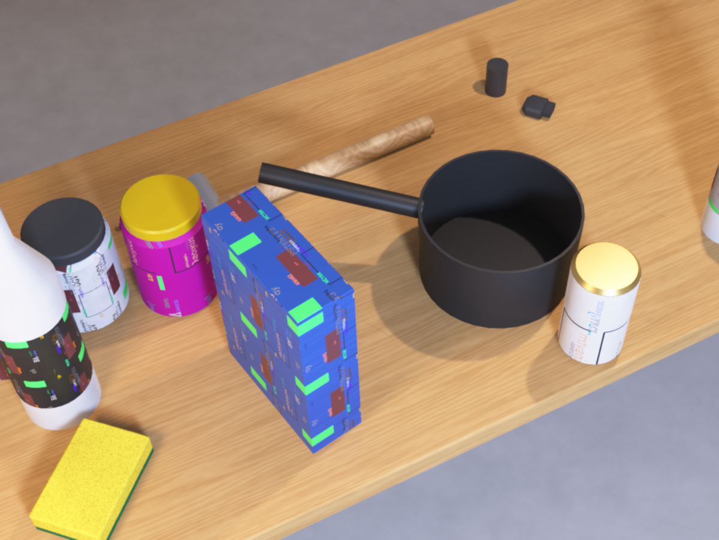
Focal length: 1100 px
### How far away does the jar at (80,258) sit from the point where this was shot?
~1.078 m

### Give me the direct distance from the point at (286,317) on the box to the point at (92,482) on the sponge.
~0.267 m

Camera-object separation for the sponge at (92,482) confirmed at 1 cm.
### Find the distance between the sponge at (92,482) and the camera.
It looks closer to 1.021 m, so I'd double-check that 1 cm.

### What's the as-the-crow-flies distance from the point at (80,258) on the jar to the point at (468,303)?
~0.39 m

